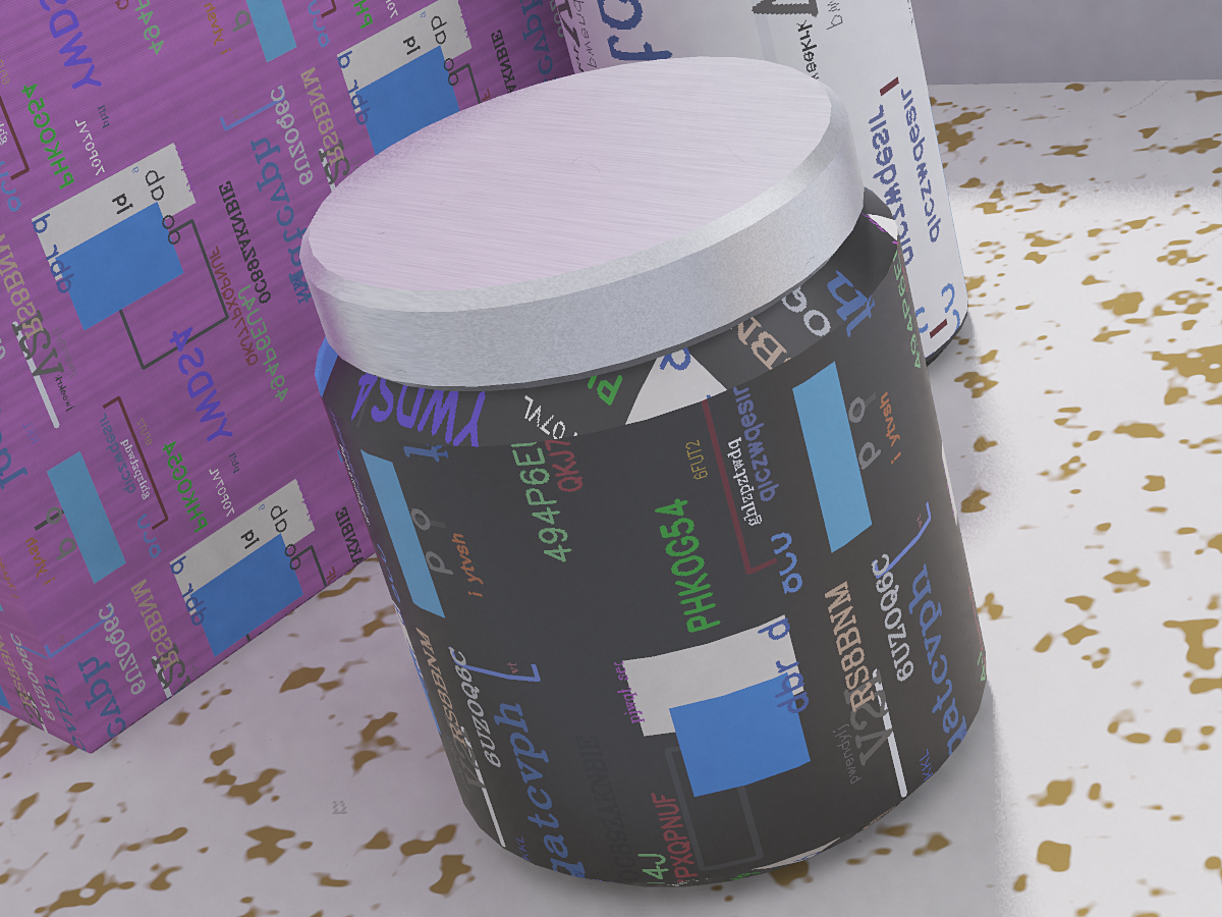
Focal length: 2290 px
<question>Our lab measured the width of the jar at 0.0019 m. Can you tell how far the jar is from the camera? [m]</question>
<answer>Roughly 0.295 m.</answer>
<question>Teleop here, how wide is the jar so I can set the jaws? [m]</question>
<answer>Roughly 0.083 m. The 0.0019 m figure must have the wrong number or unit.</answer>
